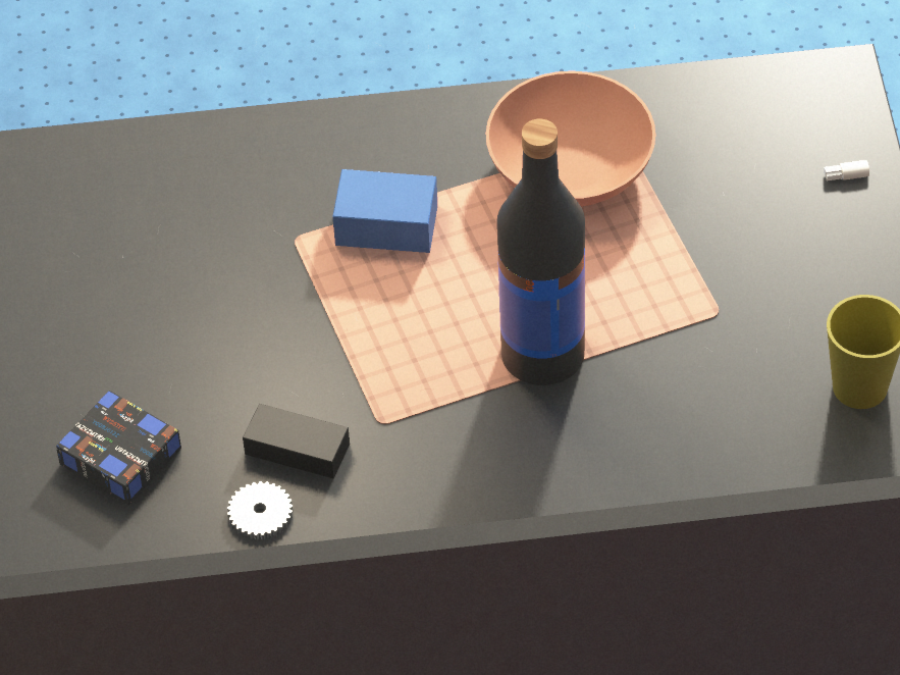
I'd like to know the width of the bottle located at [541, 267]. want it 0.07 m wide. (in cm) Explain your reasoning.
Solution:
Depth ≈ 283.6 cm
Opposite edges: (497, 252), (584, 252)
Span in pixels = 584 - 497 = 87 px
Focal length ≈ 3290 px
True span = depth × span in pixels / focal length = 283.6 × 87 / 3290 = 7.5 cm
